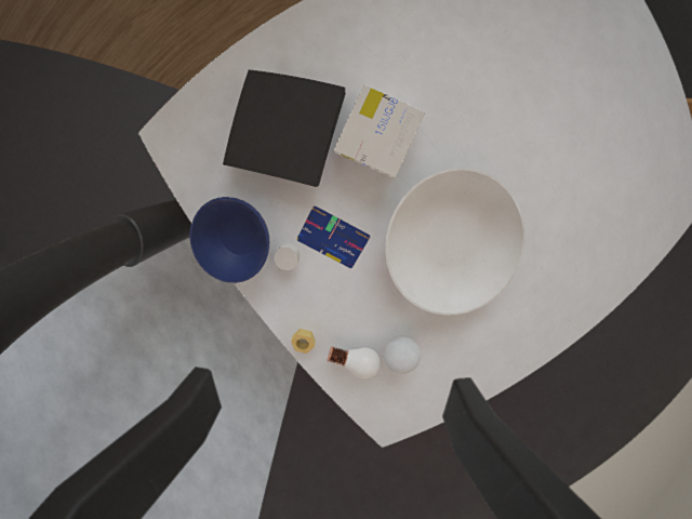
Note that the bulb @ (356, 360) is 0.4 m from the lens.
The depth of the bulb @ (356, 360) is 0.4 m.
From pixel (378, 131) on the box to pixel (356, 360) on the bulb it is 0.308 m.
